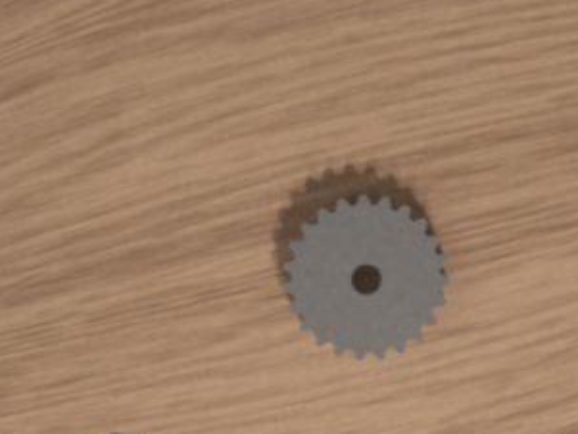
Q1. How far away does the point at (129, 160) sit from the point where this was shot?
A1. 0.221 m

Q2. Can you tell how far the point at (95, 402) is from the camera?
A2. 0.226 m

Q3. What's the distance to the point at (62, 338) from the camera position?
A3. 0.227 m

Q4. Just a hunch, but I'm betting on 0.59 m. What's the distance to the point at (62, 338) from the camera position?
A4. 0.227 m

